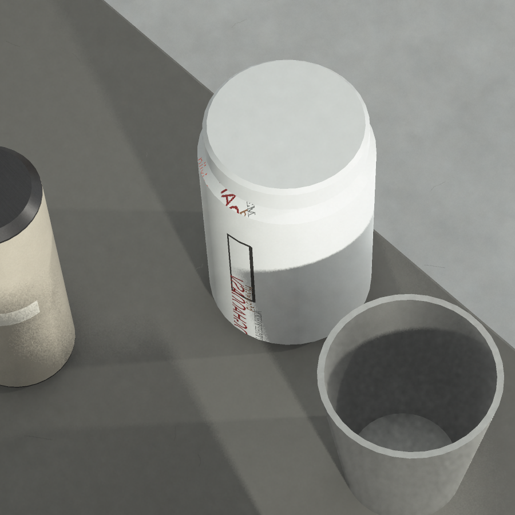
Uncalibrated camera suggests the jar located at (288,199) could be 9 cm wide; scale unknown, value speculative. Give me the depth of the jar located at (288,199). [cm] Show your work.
Real size ≈ 7.8 cm
Edges: (202, 202), (373, 202)
Size in the image = 373 - 202 = 171 px
Focal length ≈ 1860 px
Depth = focal length × real size / size in the image = 1860 × 7.8 / 171 = 84.8 cm
